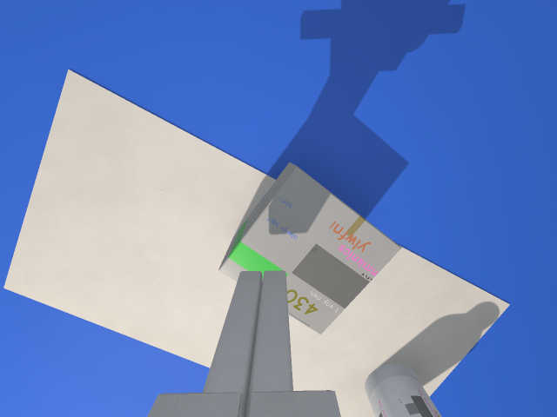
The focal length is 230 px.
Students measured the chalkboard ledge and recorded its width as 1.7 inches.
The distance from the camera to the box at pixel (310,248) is 6.3 inches.
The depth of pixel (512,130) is 8.3 inches.
